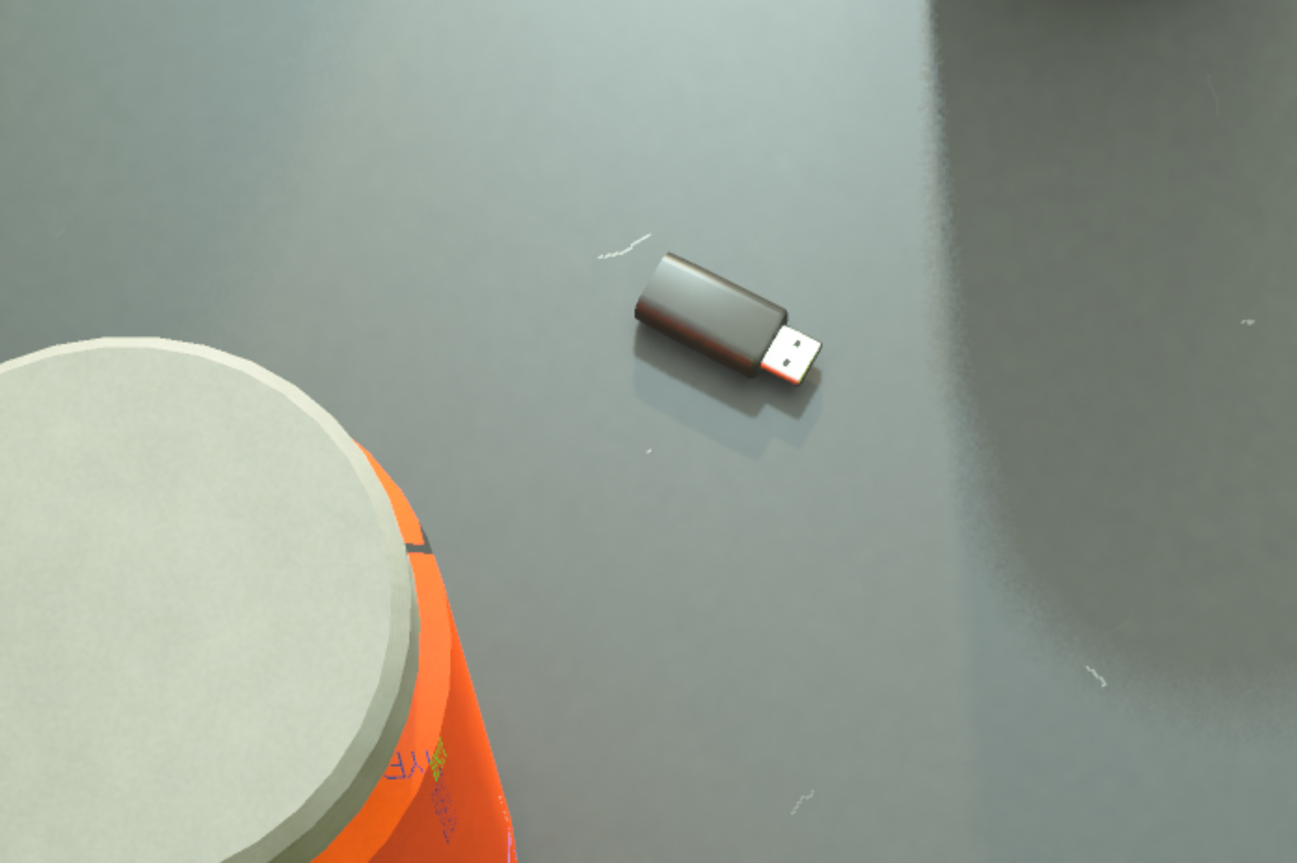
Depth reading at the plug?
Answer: ~53.8 cm
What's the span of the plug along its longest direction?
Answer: ~2.8 cm
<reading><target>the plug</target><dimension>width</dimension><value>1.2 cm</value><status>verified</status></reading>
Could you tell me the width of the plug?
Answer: 1.2 cm
